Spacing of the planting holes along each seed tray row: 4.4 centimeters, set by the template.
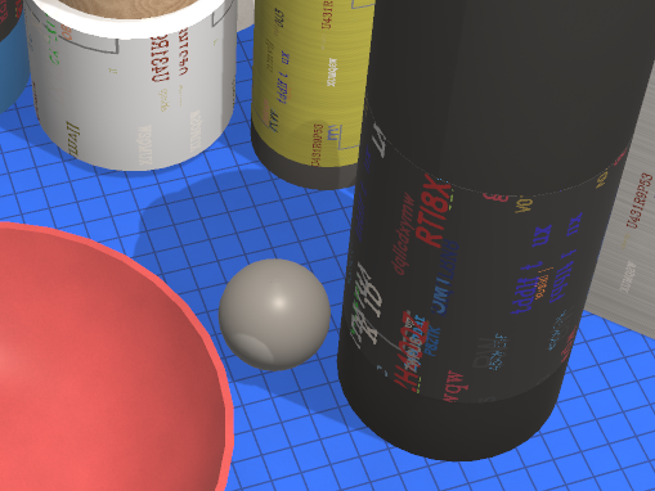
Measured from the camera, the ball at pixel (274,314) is 65.7 centimeters away.
